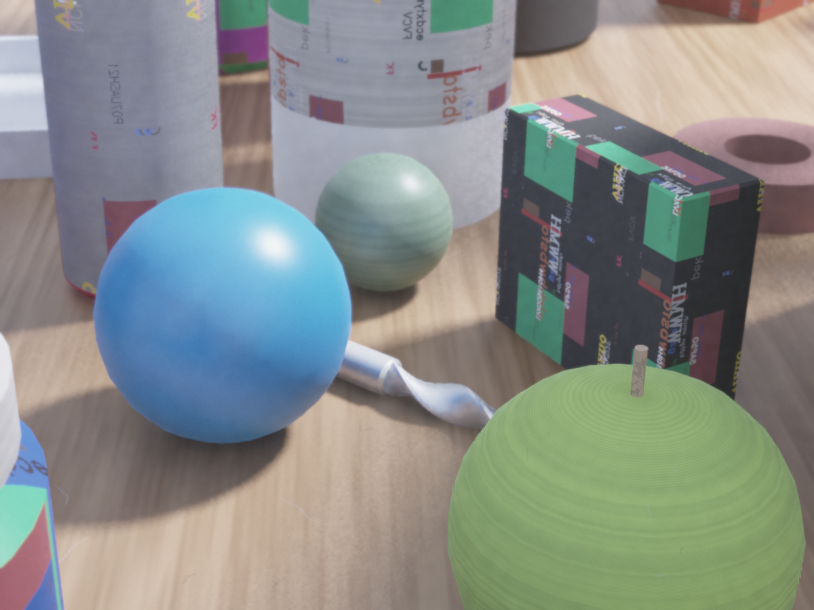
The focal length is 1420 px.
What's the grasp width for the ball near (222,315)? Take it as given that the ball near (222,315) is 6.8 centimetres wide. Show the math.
True span = 6.8 cm (as stated)
Answer: 6.8 cm
